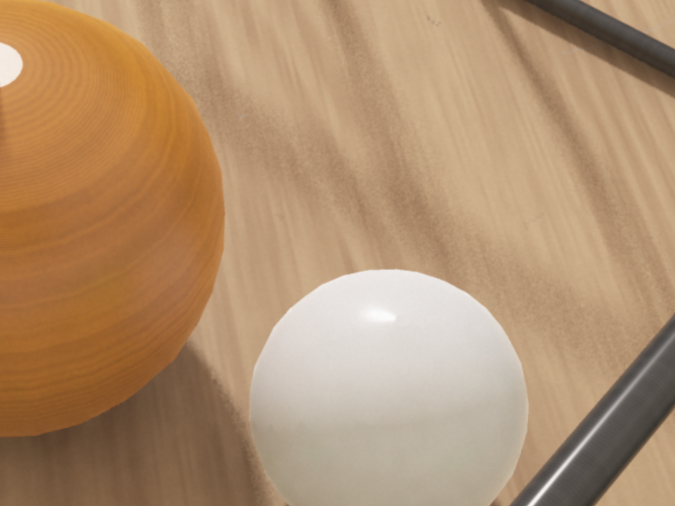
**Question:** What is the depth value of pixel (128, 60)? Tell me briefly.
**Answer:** Maybe 22.9 centimetres.

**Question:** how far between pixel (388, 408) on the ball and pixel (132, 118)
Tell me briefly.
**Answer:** Straight line: 5.2 centimetres.

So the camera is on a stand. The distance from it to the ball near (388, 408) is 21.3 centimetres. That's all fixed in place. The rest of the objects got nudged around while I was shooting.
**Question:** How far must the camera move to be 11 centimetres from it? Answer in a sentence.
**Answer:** That comes to 10.3 centimetres.

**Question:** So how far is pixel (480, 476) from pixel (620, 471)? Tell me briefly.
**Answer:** 9.4 centimetres

